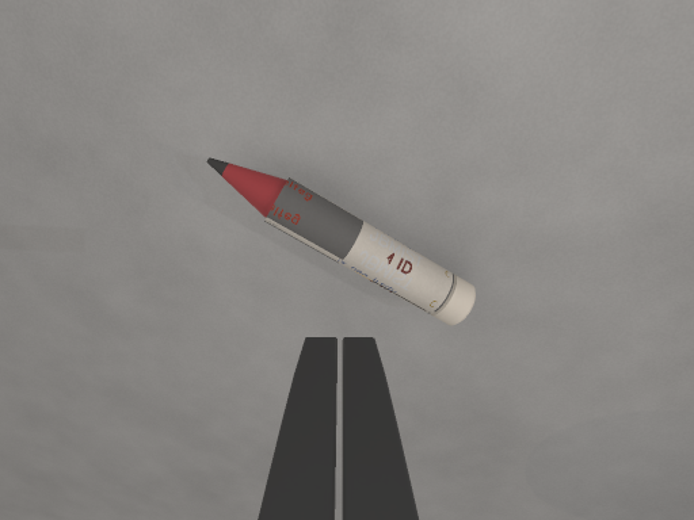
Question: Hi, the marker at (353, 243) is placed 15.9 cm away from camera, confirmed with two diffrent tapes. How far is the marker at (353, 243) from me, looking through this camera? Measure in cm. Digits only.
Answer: 15.9

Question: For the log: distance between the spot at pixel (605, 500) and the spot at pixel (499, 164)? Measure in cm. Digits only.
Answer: 20.7

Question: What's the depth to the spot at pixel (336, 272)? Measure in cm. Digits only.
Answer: 18.8

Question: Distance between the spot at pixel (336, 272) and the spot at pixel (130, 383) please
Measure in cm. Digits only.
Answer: 14.2

